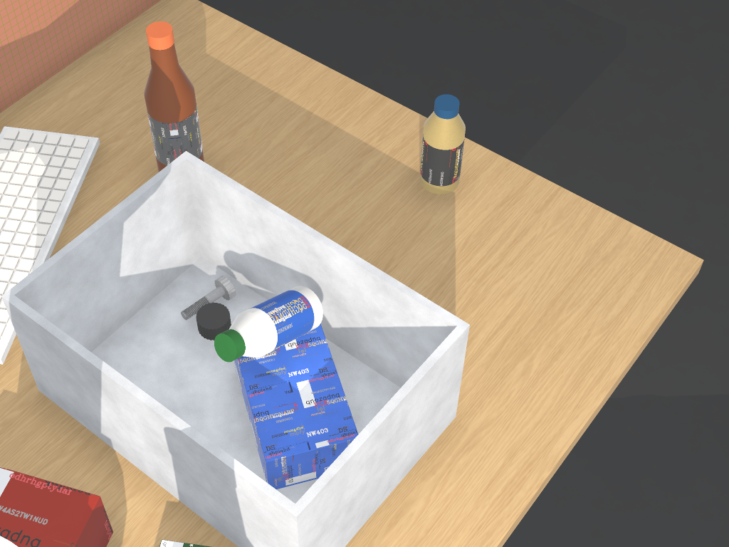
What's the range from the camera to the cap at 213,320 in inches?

48.7 inches

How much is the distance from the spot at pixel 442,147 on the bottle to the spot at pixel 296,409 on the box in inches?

15.9 inches

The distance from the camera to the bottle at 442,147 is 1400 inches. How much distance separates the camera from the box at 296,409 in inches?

43.8 inches

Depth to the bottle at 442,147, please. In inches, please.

Roughly 52.5 inches. The 1400 inches figure must have the wrong number or unit.

